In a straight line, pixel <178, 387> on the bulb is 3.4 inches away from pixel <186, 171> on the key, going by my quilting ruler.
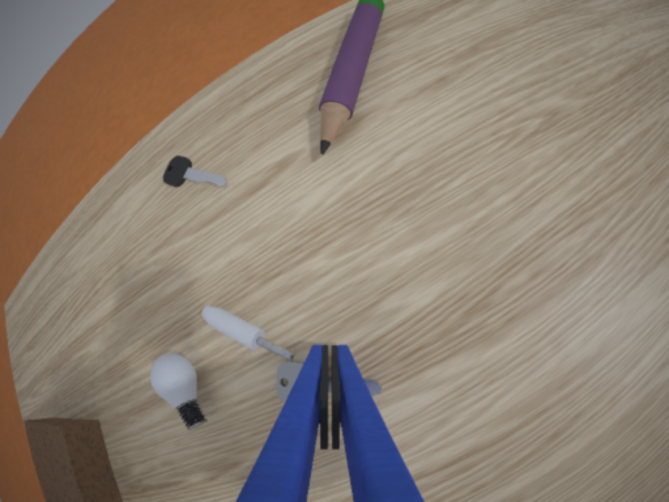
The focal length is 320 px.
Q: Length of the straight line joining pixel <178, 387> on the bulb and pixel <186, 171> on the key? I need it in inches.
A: 3.4 inches.
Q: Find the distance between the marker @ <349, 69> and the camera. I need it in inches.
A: 4.1 inches.
